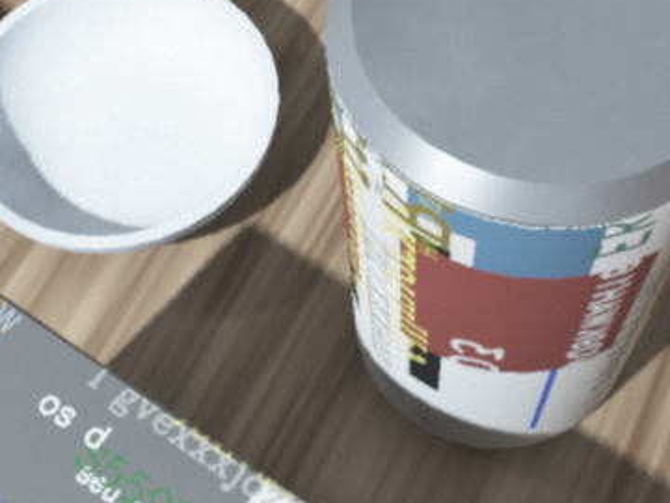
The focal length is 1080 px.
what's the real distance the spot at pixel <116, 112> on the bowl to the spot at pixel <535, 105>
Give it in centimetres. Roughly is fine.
I'd say 17cm.
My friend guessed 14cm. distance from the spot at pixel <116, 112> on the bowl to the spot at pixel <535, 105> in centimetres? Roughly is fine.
Around 17cm, point to point.
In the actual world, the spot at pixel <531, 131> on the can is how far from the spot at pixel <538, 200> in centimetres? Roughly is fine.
They're about 1cm apart.
